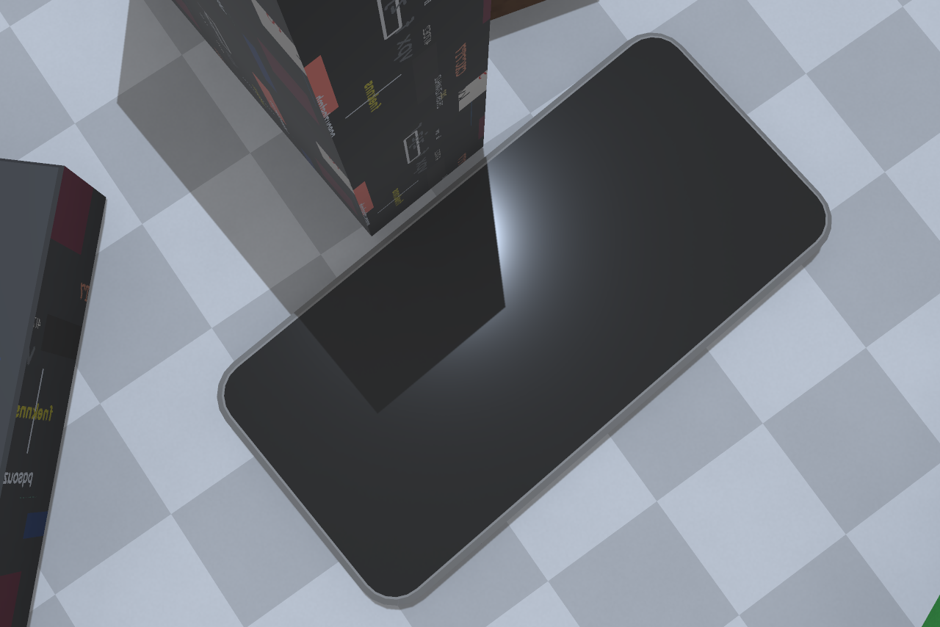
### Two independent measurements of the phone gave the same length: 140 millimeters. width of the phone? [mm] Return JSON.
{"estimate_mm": 67}

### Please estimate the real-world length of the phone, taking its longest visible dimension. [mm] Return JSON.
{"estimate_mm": 140}

